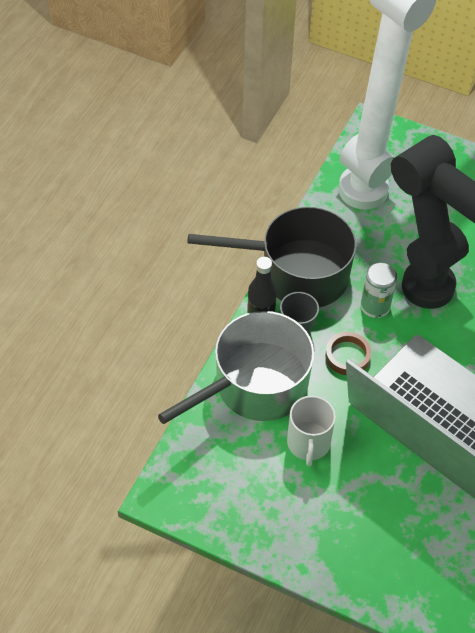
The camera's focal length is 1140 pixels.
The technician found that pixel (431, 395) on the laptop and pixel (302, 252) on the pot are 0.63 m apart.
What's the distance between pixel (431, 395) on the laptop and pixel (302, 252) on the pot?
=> 0.63 m
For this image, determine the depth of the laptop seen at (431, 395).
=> 3.26 m
